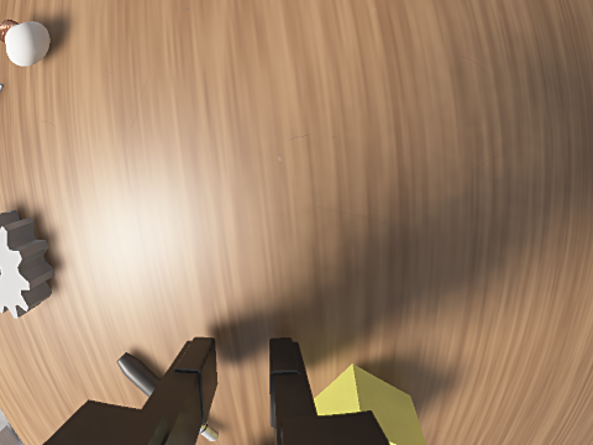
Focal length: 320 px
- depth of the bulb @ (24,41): 0.08 m.
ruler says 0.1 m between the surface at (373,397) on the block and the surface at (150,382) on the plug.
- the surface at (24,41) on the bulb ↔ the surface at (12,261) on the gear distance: 0.098 m.
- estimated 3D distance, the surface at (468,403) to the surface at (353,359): 0.077 m.
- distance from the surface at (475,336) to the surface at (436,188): 0.071 m.
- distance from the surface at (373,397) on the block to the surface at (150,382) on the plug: 0.1 m.
